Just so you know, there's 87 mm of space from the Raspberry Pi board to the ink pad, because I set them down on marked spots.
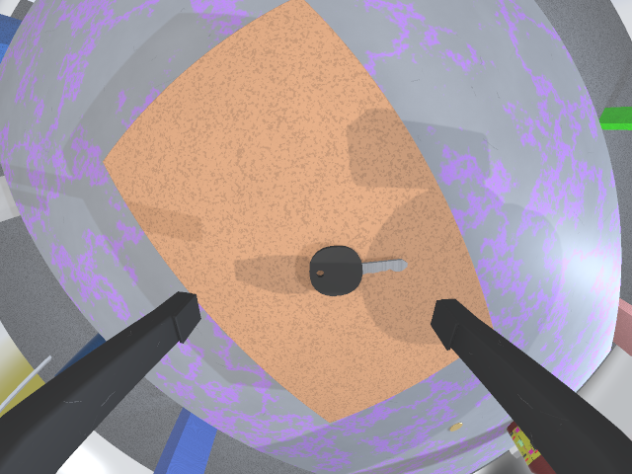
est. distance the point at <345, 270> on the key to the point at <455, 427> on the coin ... 318 mm.
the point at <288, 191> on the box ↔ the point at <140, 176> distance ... 87 mm.
